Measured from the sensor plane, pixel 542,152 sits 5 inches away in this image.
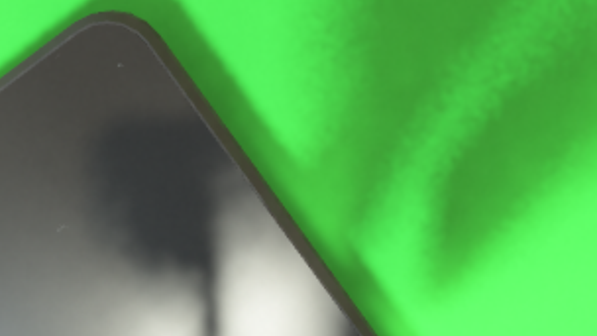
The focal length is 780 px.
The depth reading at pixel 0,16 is 4.6 inches.
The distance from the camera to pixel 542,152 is 5 inches.
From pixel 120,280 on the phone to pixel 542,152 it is 2.8 inches.
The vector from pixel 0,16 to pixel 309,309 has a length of 2.6 inches.
